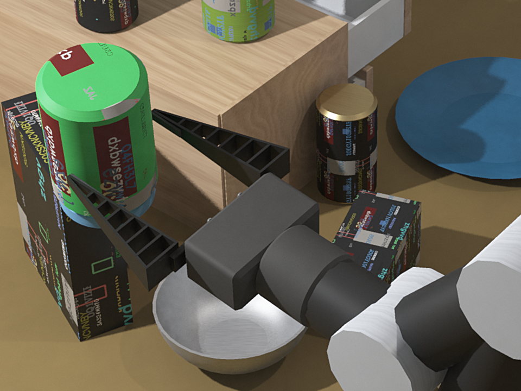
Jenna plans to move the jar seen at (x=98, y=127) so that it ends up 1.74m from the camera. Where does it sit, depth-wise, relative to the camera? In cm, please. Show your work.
Real size ≈ 8.6 cm
Edges: (45, 144), (152, 125)
Size in the image = √((152 − 45)² + (144 − 125)²) = 109 px
Focal length ≈ 1710 px
Depth = focal length × real size ÷ size in the image = 1710 × 8.6 ÷ 109 = 134.9 cm
